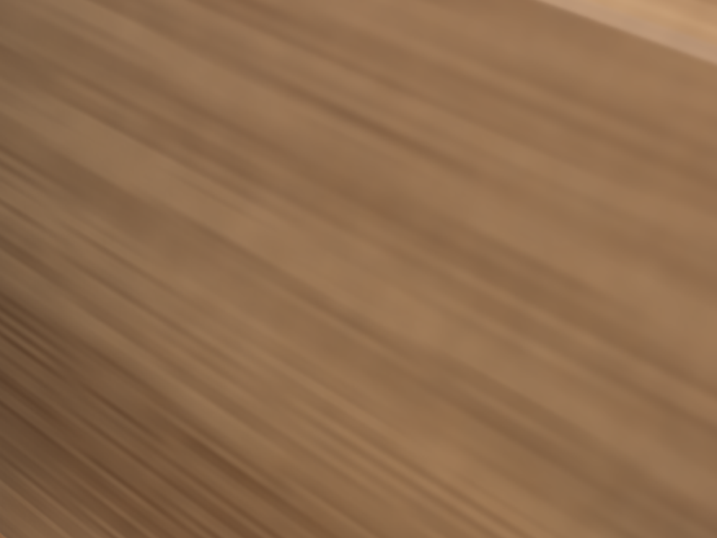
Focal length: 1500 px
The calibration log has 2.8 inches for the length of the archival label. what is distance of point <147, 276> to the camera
7.5 inches

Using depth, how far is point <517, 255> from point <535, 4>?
1 inch

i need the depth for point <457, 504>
6.5 inches

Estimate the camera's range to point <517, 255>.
5.7 inches

